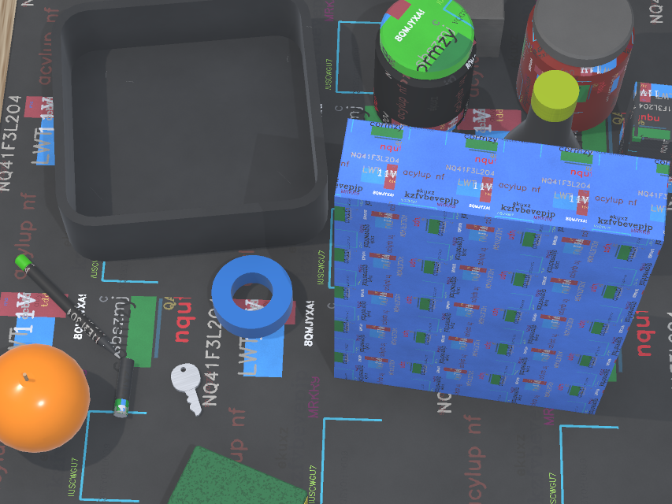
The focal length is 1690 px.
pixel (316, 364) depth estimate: 127.5 centimeters
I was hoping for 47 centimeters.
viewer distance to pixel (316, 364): 127.5 centimeters
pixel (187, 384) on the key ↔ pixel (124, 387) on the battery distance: 4.7 centimeters
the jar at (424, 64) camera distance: 126.7 centimeters
